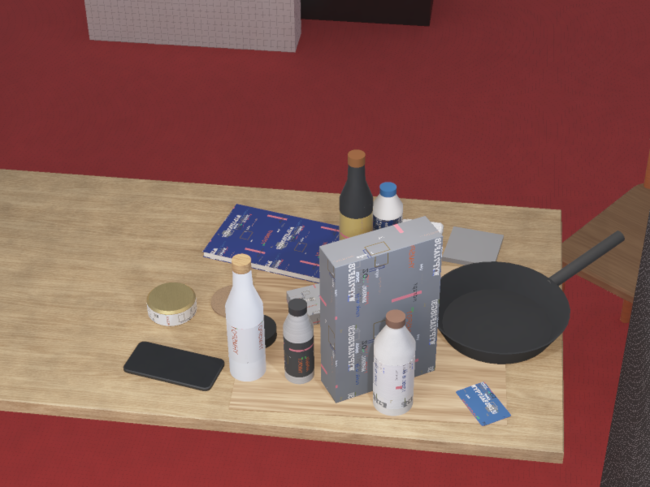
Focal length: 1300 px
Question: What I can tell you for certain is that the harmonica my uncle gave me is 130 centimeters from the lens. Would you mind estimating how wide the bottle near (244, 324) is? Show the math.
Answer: Depth ≈ 205.3 cm
Edge pixels: (226, 318), (263, 316)
Apparent size = √((263 − 226)² + (318 − 316)²) = 37 px
Real size = depth × apparent size / focal length = 205.3 × 37 / 1300 = 5.8 cm
